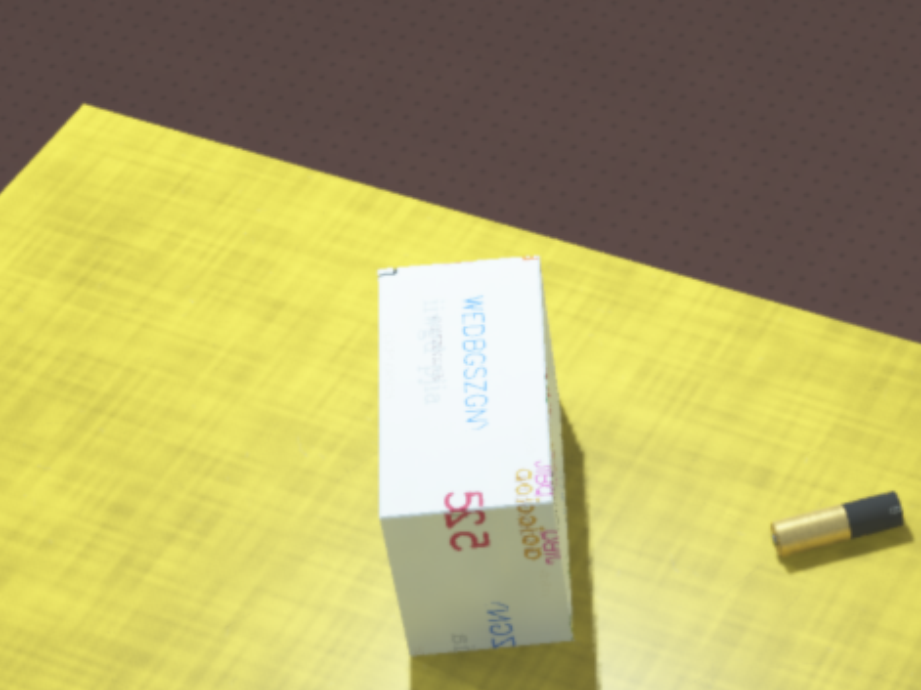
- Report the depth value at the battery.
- about 1110 millimeters
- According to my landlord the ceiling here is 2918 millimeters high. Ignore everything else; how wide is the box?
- about 65 millimeters
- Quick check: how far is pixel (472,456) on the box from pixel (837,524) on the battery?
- about 147 millimeters
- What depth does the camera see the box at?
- about 1046 millimeters
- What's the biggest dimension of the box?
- about 149 millimeters
